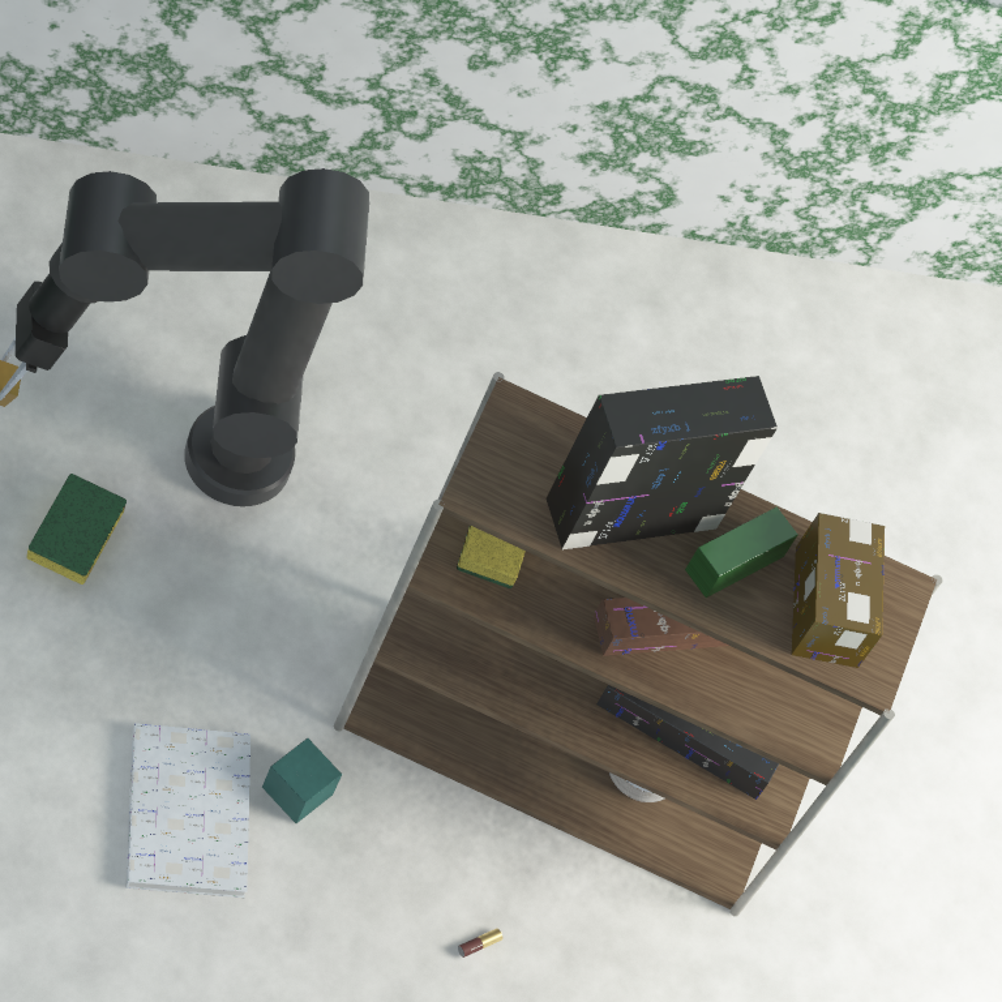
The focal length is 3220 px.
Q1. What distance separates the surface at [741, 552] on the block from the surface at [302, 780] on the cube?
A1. approximately 0.61 m

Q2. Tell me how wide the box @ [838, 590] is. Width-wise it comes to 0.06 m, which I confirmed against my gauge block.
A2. 0.06 m

